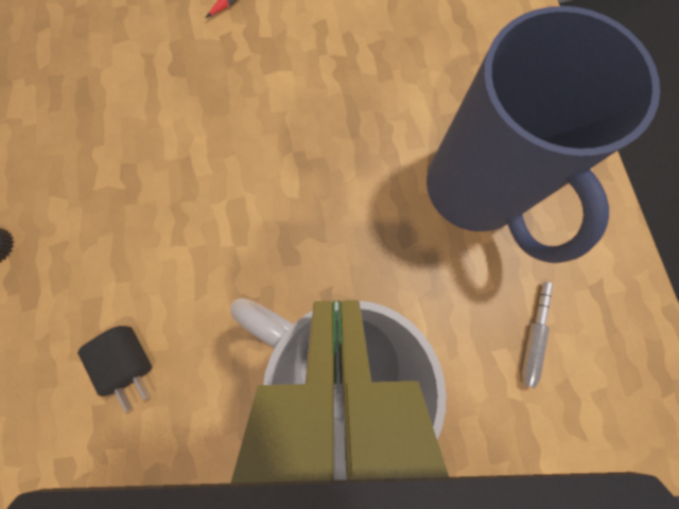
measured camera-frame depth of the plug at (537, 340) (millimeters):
226
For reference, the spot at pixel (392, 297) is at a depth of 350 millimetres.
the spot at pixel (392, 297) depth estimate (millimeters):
350
